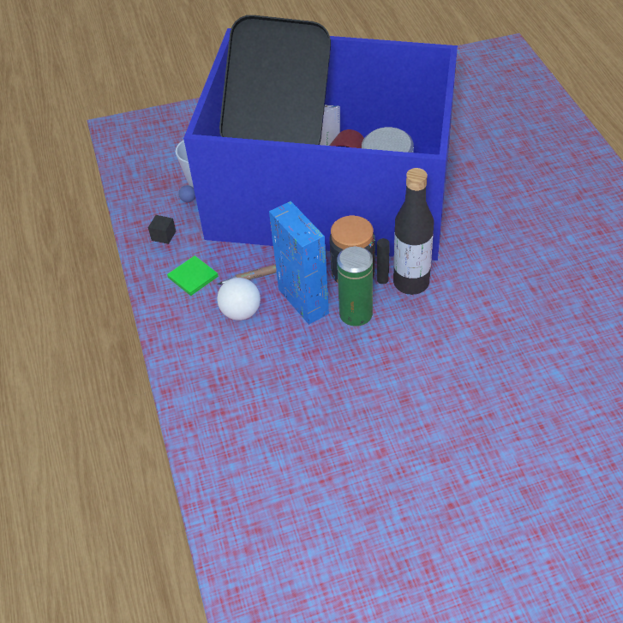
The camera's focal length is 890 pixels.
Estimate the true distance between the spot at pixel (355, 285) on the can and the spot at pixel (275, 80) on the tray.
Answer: about 38 cm
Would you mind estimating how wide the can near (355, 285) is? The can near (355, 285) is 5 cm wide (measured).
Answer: 5 cm
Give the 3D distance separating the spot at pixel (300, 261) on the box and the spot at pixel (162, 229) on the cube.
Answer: about 32 cm
